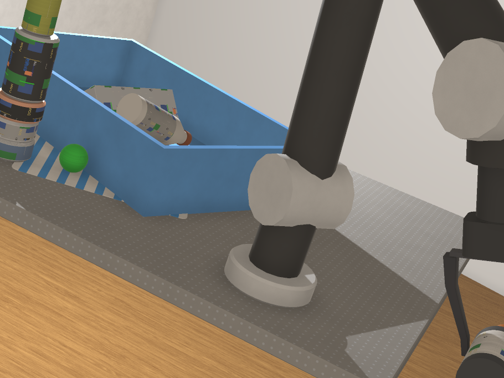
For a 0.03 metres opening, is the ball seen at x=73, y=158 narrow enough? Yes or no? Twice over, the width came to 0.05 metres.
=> no
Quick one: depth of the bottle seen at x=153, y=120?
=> 1.76 metres
